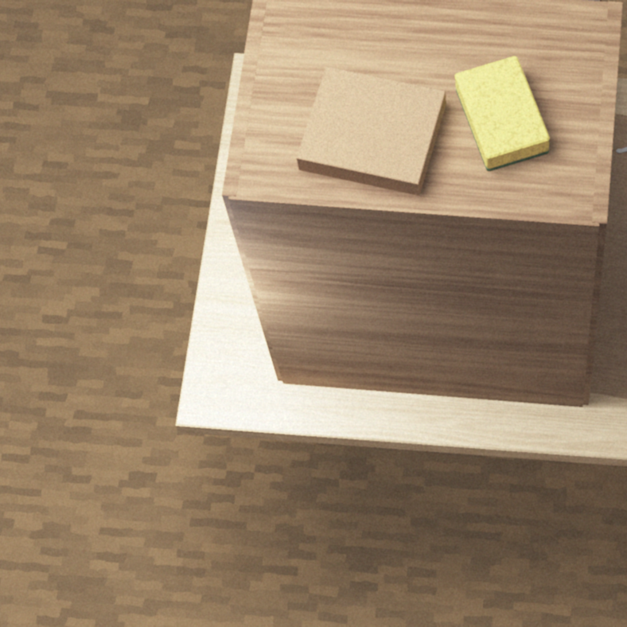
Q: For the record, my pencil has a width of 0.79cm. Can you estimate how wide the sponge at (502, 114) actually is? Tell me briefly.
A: For the sponge at (502, 114), the width is 7cm.
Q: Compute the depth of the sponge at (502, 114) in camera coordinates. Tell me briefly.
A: The sponge at (502, 114) is at a depth of 204cm.
